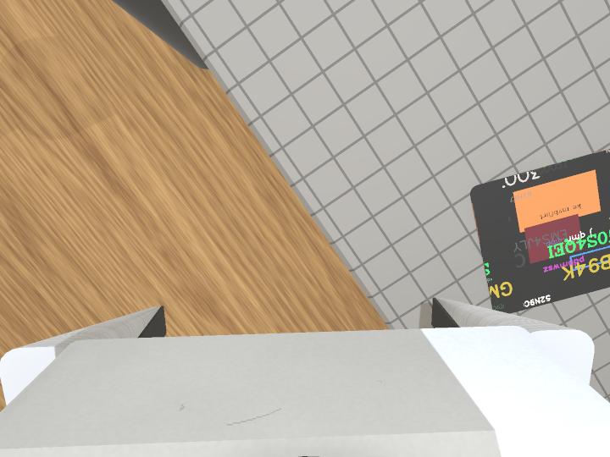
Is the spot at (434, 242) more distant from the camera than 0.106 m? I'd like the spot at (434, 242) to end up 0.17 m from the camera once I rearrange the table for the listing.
yes
